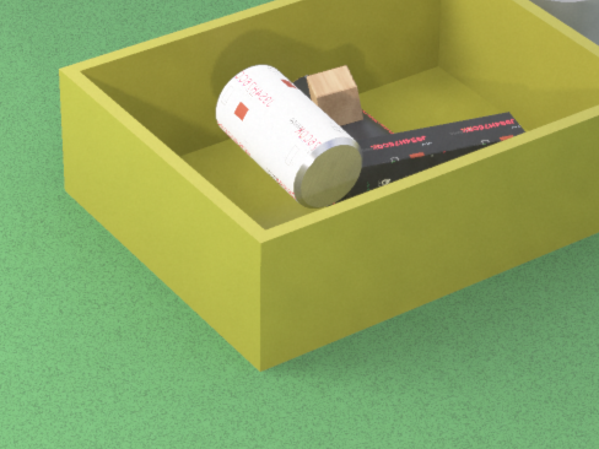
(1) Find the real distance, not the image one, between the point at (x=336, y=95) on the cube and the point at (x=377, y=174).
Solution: Around 0.11m
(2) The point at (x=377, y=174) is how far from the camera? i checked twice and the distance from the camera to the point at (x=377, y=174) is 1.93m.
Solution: 1.93m
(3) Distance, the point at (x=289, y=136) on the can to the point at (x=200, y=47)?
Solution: Around 0.19m
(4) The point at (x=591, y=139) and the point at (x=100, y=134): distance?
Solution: Around 0.4m
